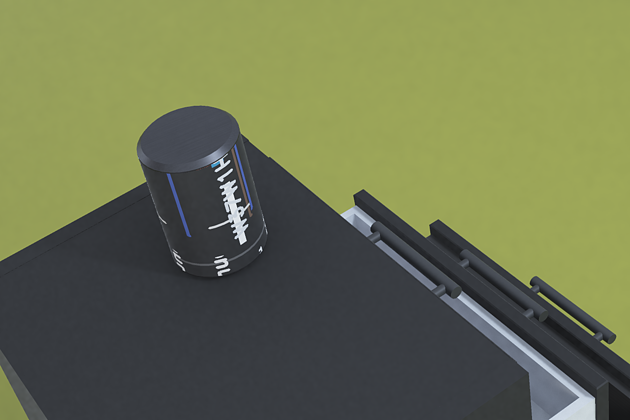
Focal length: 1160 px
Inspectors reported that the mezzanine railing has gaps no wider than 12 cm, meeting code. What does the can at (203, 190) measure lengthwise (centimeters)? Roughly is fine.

13 cm, roughly.

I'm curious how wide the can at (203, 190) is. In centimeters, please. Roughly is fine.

Around 7 cm, I'd say.

